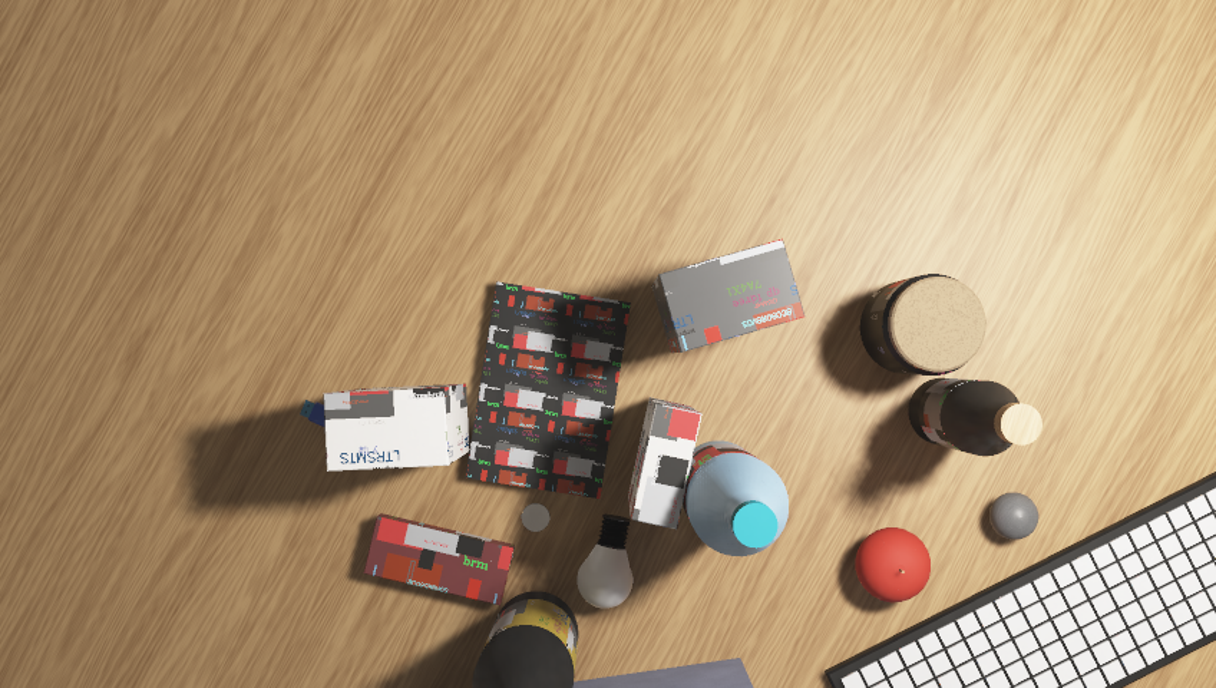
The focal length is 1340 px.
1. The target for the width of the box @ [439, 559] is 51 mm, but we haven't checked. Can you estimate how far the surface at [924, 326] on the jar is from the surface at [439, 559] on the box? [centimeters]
approximately 46 cm
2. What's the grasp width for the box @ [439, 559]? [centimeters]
approximately 5.3 cm
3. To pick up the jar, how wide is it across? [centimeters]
approximately 7.9 cm
